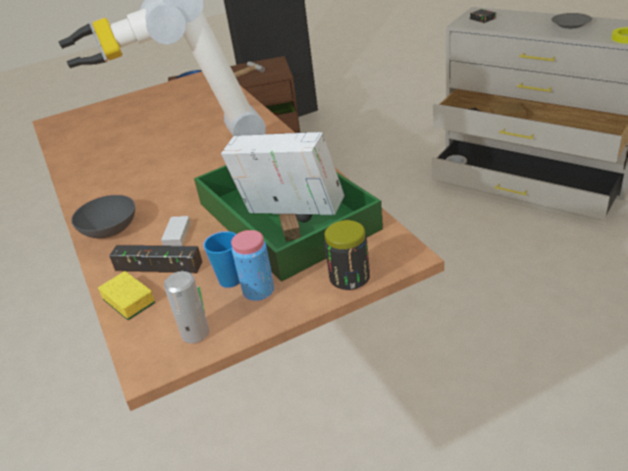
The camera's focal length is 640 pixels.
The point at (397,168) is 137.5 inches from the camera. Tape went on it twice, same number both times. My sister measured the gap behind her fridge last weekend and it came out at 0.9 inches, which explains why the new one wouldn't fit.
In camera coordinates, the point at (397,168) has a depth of 137.5 inches.
